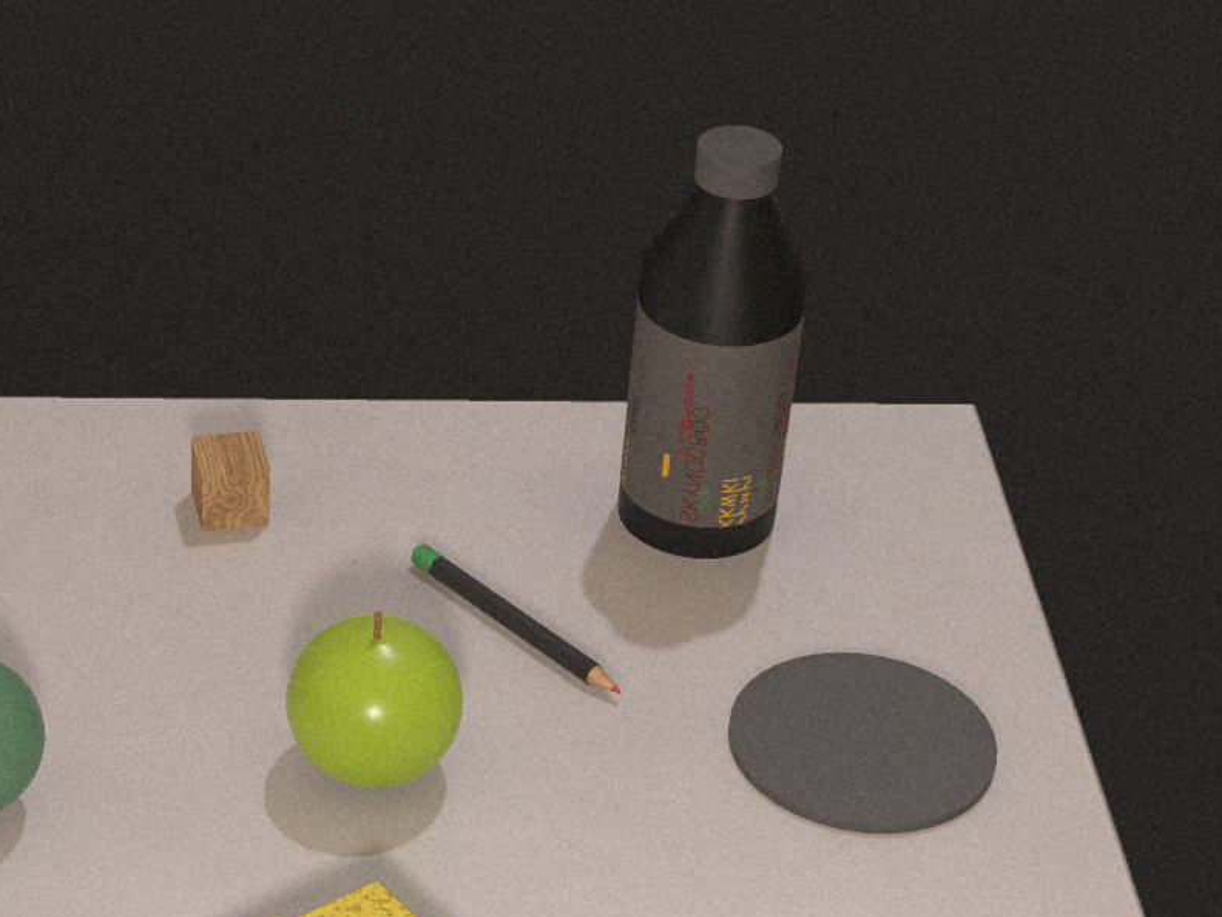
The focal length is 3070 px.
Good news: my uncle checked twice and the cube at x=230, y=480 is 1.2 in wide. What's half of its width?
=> 0.6 in
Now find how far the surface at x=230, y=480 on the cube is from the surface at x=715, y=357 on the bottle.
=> about 7.7 in
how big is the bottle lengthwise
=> about 6.8 in
